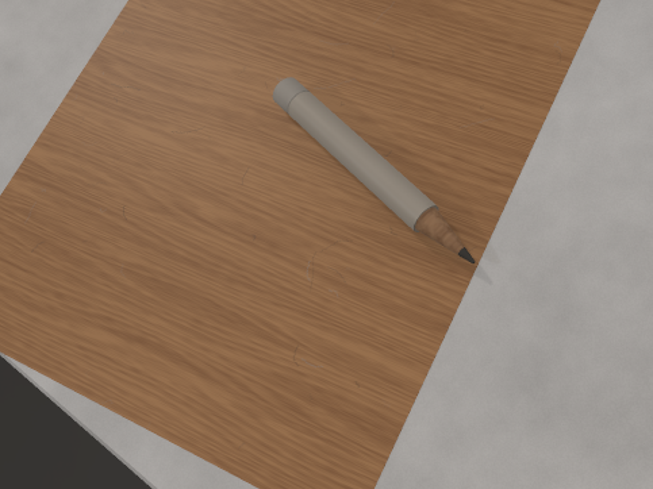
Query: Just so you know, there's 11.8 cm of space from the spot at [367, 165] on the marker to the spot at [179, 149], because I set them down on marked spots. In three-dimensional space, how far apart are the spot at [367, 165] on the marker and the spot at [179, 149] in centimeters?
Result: 11.8 cm.
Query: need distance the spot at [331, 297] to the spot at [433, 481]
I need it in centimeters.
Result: 10.2 cm.
